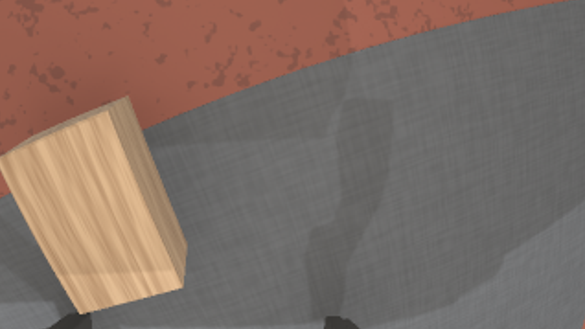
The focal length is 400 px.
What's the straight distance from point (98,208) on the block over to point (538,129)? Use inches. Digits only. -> 7
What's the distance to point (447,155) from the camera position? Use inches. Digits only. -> 5.9
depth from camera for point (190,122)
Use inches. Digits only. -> 5
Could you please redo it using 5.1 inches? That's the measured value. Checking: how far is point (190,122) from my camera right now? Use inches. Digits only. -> 5.1
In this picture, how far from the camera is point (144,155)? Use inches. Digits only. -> 4.7
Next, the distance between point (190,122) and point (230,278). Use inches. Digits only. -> 2.5
